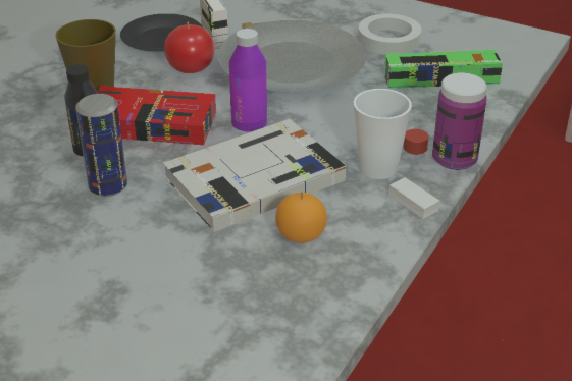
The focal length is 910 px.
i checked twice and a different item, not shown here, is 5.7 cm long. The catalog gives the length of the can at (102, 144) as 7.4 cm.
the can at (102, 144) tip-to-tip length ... 7.4 cm.
